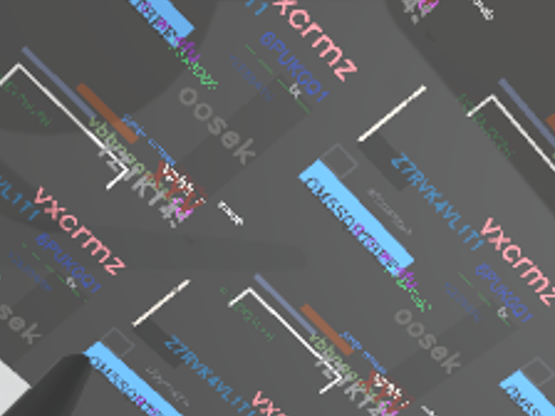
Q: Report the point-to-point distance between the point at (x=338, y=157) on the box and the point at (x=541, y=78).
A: 4.1 centimetres.
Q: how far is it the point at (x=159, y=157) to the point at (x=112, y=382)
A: 5.5 centimetres.
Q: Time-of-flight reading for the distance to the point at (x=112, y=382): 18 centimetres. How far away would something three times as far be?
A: 54 centimetres.
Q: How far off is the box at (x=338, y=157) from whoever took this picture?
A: 15.3 centimetres.
